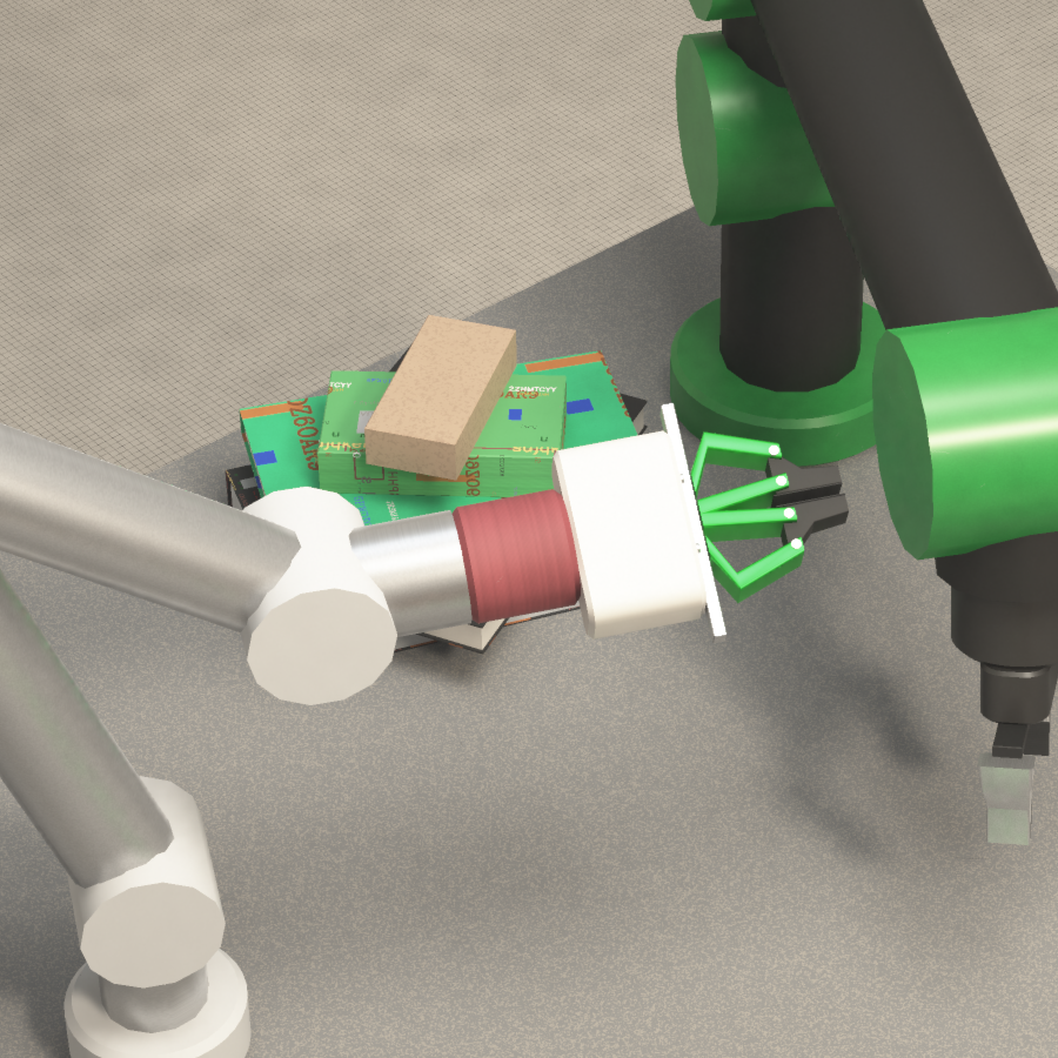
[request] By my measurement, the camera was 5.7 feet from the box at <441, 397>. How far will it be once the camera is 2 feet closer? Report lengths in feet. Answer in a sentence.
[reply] Going by the figure you gave, it's 3.7 feet.
